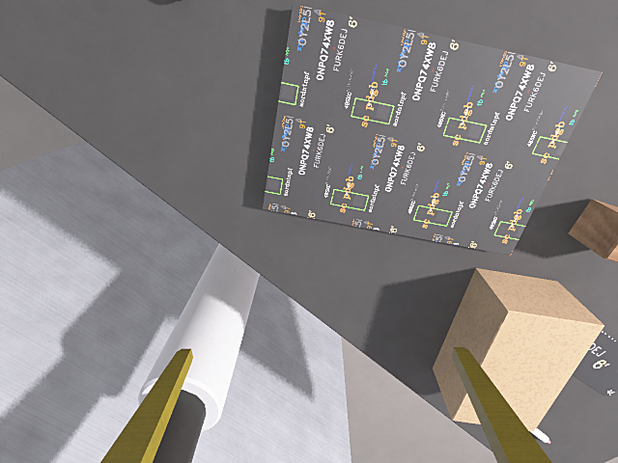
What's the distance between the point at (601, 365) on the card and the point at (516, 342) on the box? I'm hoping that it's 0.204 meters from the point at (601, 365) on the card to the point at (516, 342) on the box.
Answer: roughly 0.171 meters
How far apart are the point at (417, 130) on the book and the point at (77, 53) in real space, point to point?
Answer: Around 0.25 meters, point to point.
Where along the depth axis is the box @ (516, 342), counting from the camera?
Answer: I'd estimate 0.284 meters.
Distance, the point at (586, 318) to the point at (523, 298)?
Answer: They're about 0.045 meters apart.
